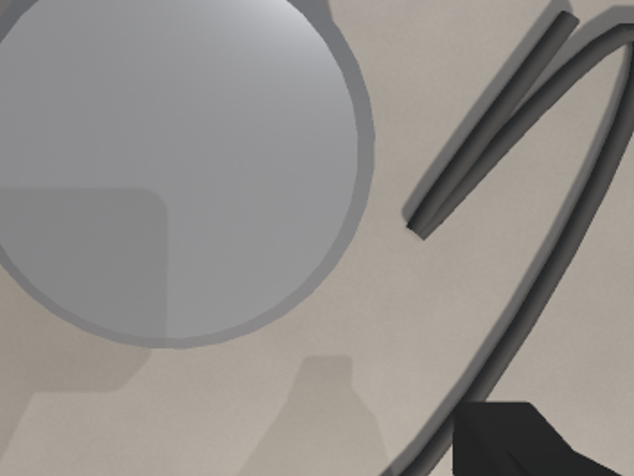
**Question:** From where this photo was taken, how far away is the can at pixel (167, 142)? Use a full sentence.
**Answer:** Along the camera's viewing axis, the can at pixel (167, 142) is 6 inches out.

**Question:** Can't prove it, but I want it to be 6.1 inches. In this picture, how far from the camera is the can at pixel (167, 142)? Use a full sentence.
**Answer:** The can at pixel (167, 142) sits 6 inches from the camera.

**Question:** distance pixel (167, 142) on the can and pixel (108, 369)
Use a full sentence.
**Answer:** The distance from pixel (167, 142) on the can to pixel (108, 369) is 2.9 inches.

